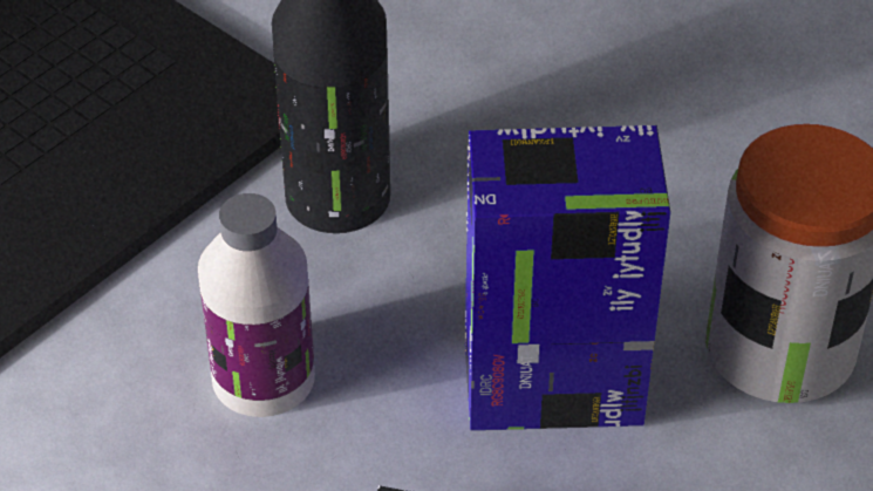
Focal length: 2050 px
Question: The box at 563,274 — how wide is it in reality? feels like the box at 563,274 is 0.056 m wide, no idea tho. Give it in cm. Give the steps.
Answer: Distance ≈ 105.9 cm
Edge pixels: (466, 278), (661, 278)
Apparent span = 661 − 466 = 195 px
True span = distance × apparent span / focal length = 105.9 × 195 / 2050 = 10.1 cm
